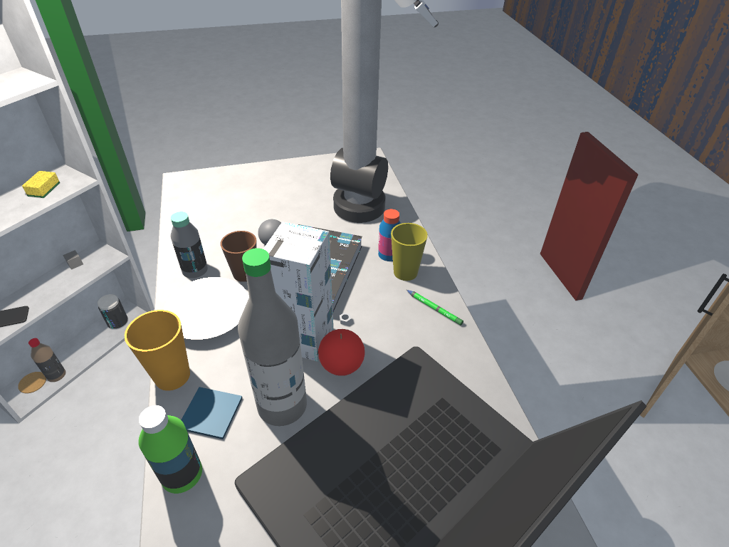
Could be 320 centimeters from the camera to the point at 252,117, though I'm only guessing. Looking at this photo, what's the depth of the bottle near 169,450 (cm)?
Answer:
Roughly 60.8 centimeters
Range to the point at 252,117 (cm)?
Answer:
Roughly 332.1 centimeters
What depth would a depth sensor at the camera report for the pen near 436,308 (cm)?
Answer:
Roughly 91.4 centimeters
